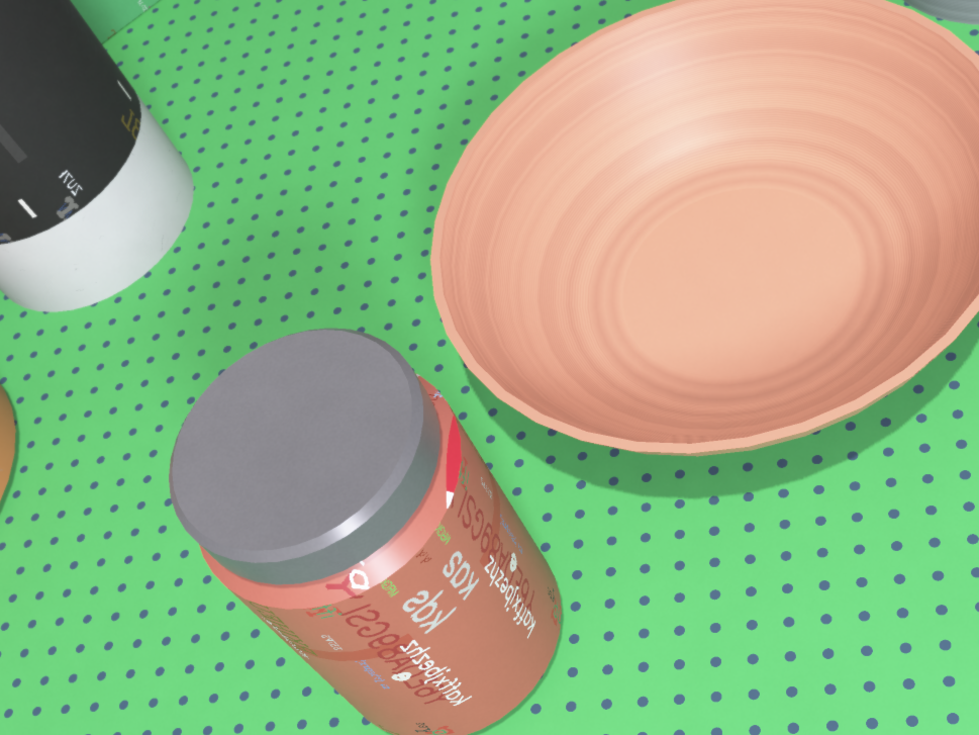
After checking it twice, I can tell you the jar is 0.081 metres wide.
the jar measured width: 0.081 metres
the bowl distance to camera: 0.581 metres
